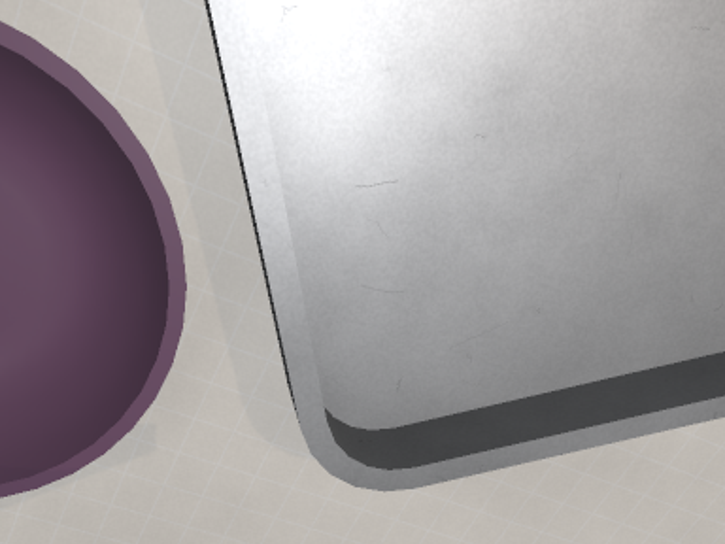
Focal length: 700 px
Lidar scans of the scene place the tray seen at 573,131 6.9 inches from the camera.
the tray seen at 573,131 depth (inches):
6.9
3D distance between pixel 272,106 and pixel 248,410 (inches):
3.1
